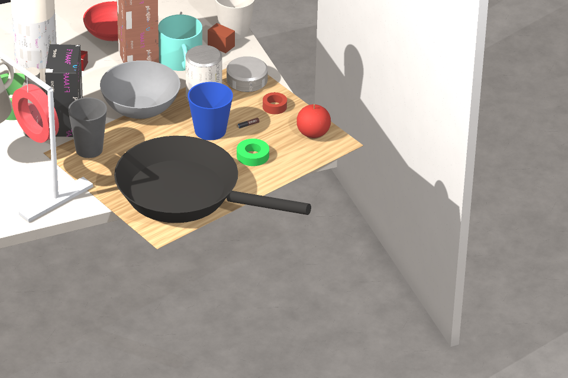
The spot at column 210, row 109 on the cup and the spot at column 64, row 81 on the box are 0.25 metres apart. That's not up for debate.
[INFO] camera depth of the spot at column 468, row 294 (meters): 4.61
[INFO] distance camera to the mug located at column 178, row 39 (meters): 4.24
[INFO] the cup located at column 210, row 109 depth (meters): 4.08
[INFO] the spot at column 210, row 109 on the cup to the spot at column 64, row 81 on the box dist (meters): 0.25
